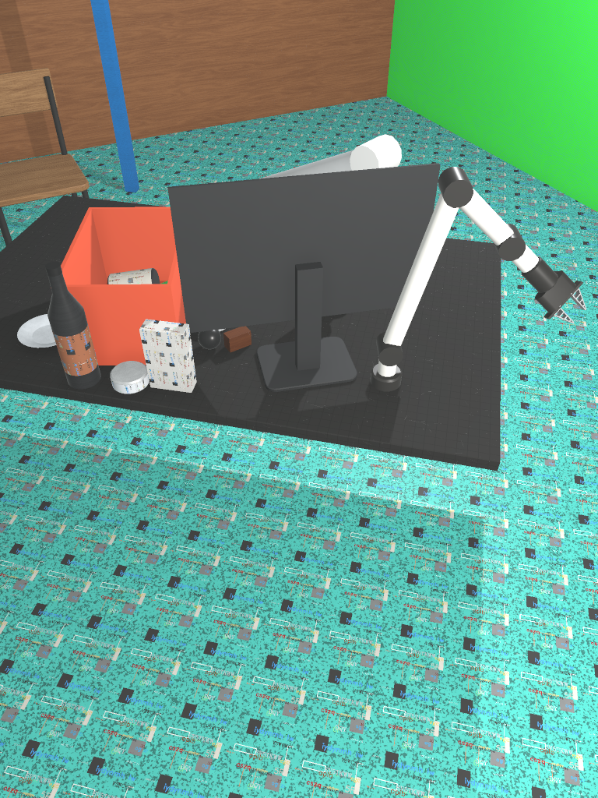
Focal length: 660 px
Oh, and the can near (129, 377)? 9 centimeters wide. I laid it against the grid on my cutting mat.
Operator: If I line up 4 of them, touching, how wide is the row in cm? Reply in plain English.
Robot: It works out to 36 centimeters.
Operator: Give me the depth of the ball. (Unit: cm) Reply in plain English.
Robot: The range from the camera to the ball is 177 centimeters.
